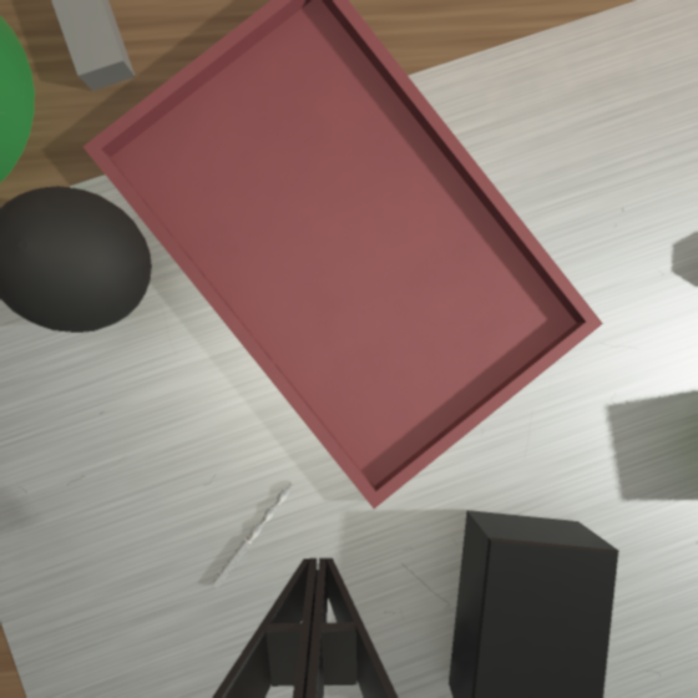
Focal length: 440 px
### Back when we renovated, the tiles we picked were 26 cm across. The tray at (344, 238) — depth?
Approximately 17.2 cm.

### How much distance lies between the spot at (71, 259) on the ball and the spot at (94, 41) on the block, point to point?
Straight line: 9.6 cm.

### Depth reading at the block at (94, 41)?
I'd say 16.3 cm.

